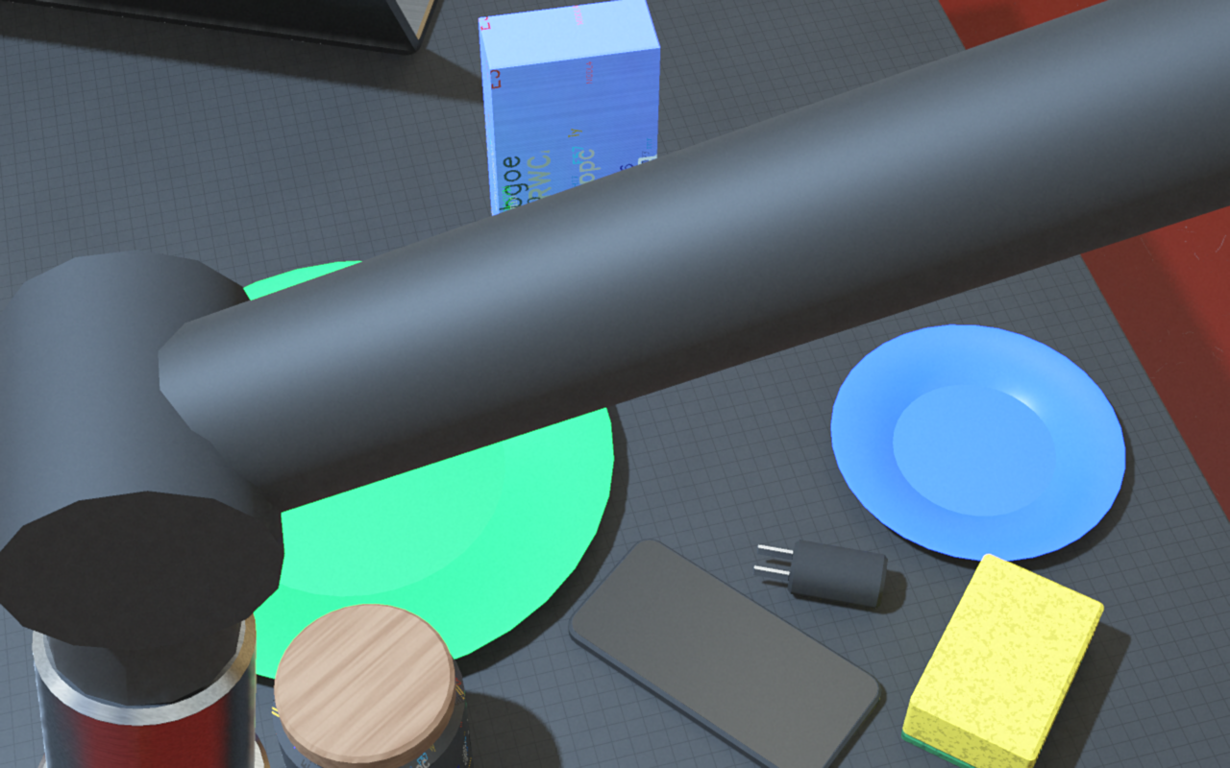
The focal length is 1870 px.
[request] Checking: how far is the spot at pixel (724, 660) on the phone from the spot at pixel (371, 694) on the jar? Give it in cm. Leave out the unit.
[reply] 19.4
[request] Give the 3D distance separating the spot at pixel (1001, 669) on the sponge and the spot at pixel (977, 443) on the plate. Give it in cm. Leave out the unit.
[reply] 15.9
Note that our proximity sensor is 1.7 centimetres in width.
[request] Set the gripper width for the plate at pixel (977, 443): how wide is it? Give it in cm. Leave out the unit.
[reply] 15.3
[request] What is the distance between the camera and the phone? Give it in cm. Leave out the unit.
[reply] 91
